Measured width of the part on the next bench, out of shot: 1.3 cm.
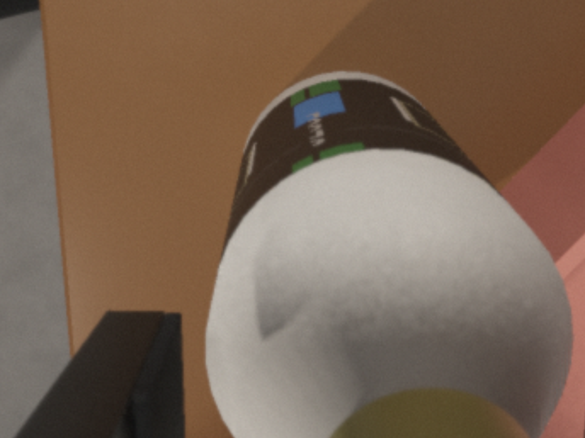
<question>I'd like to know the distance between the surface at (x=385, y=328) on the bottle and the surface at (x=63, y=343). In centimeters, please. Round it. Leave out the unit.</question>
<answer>118</answer>
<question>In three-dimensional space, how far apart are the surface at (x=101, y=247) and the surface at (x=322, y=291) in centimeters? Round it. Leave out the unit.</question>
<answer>16</answer>
